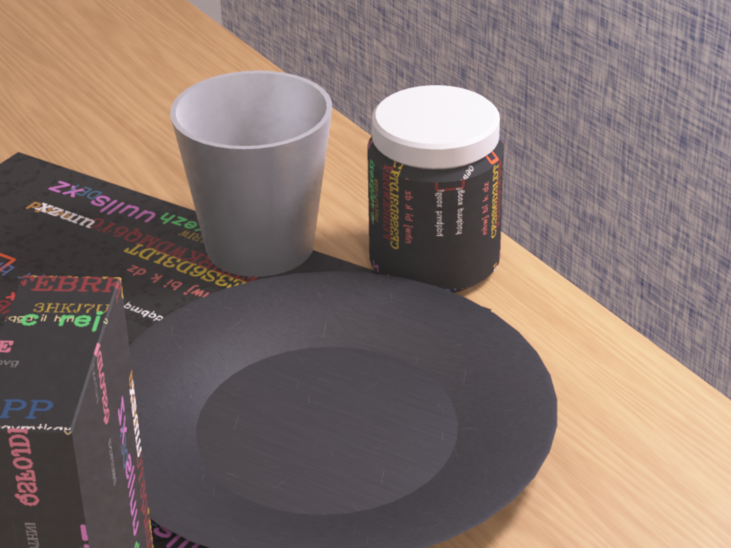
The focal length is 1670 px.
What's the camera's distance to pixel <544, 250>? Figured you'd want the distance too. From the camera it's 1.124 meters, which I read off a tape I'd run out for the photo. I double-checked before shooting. 1.124 meters
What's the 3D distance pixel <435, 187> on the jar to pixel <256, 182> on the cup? approx. 0.074 meters
